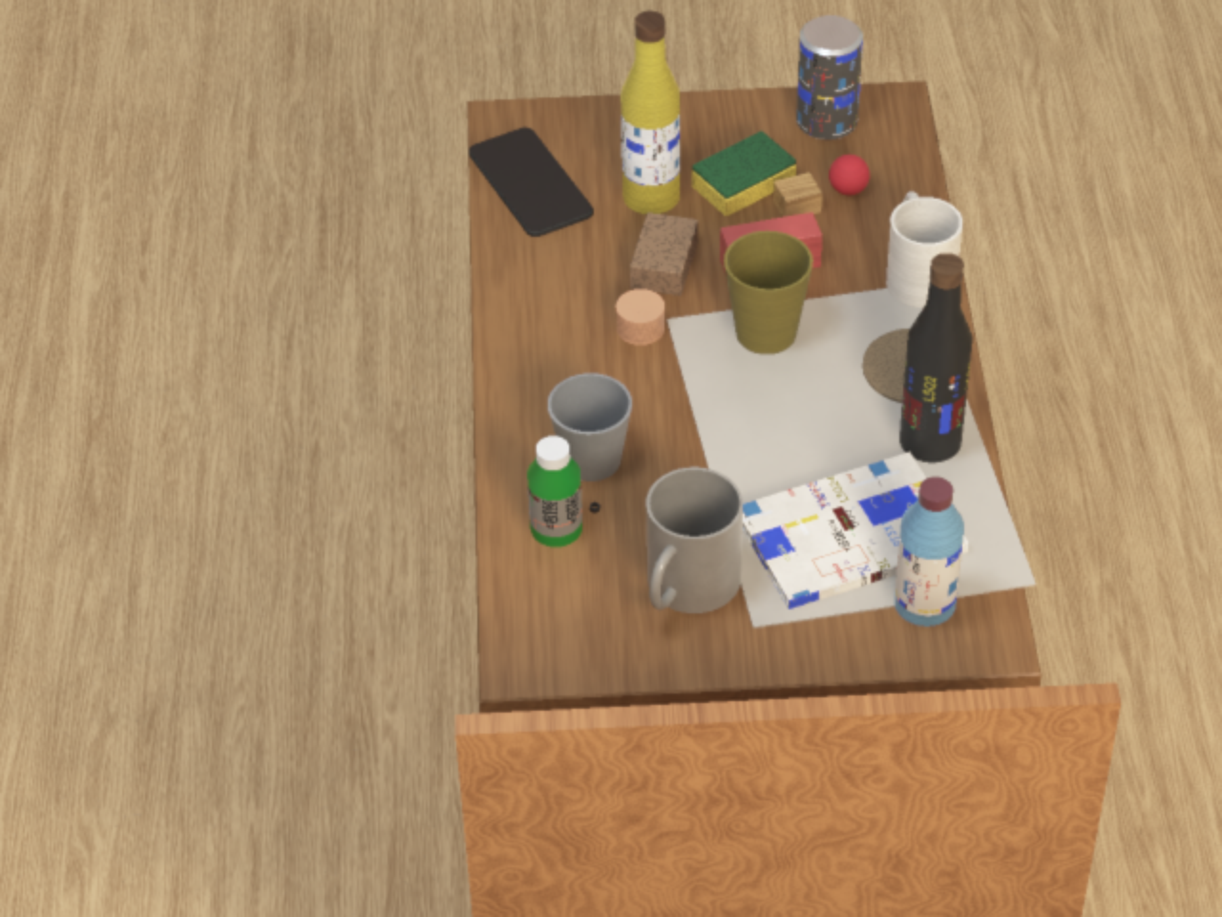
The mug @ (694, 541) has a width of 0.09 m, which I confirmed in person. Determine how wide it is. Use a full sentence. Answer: The span of the mug @ (694, 541) from edge to edge is 0.09 m.
